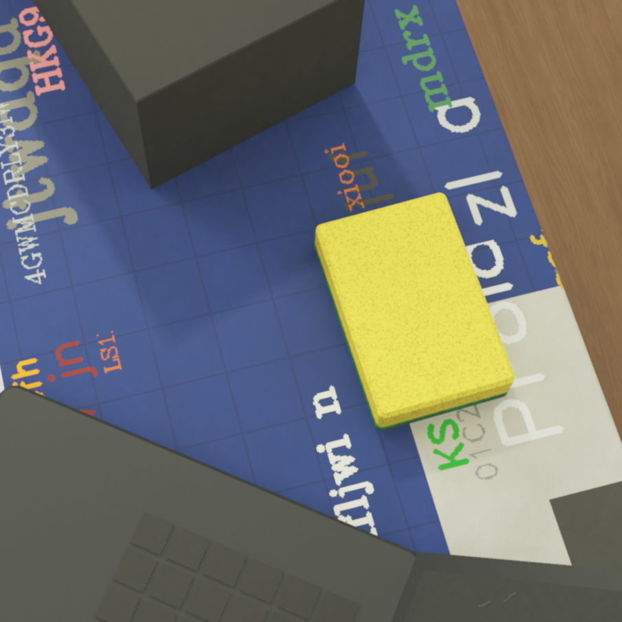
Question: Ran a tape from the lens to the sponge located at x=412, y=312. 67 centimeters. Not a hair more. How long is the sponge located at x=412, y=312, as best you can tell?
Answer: About 11.3 centimeters.

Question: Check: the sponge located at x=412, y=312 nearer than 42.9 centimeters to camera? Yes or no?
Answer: No.

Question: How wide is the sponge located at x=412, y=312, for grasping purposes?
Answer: About 7.4 centimeters.

